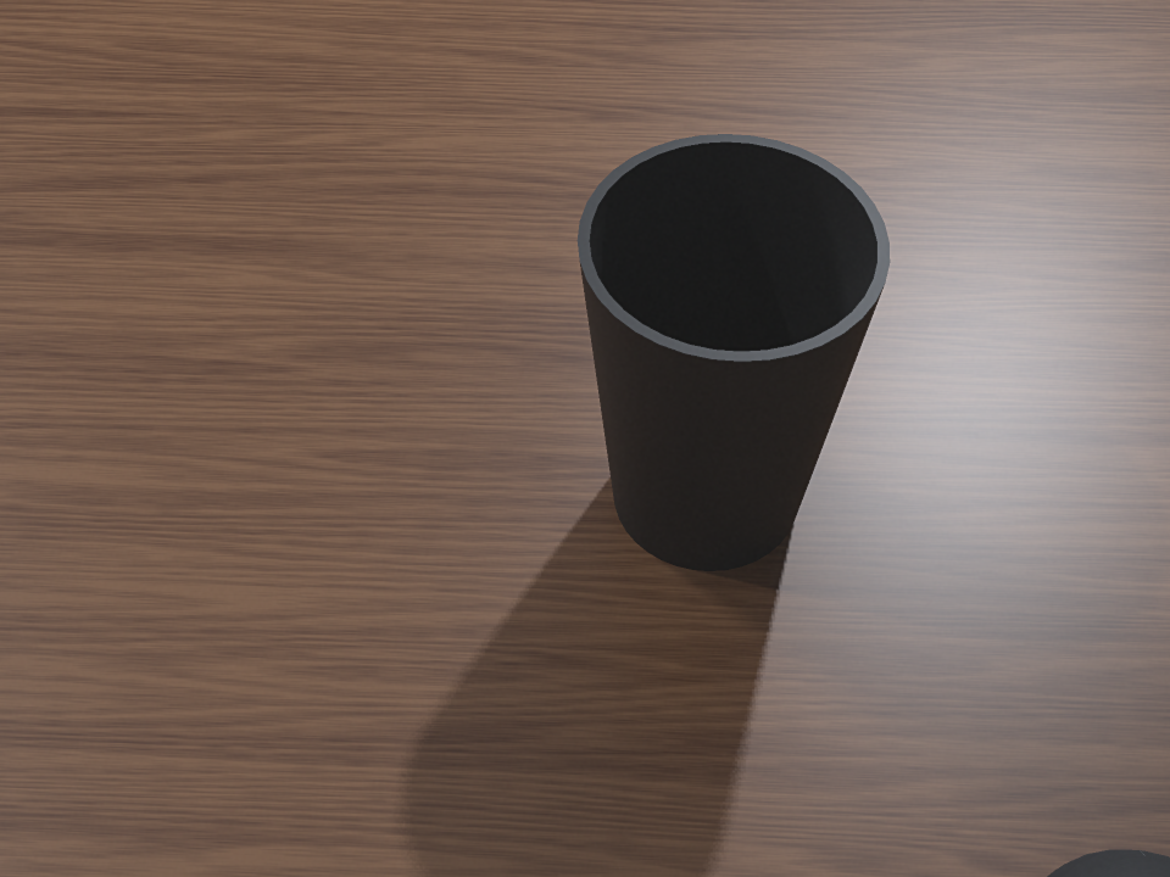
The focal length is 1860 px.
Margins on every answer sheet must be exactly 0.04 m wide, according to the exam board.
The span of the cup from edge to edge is 0.07 m.
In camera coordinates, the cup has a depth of 0.52 m.
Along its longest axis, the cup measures 0.12 m.
